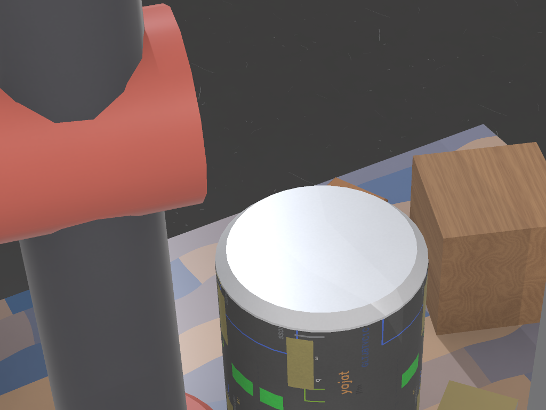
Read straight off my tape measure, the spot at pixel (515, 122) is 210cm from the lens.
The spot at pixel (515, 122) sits 210cm from the camera.
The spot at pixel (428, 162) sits 55.6cm from the camera.
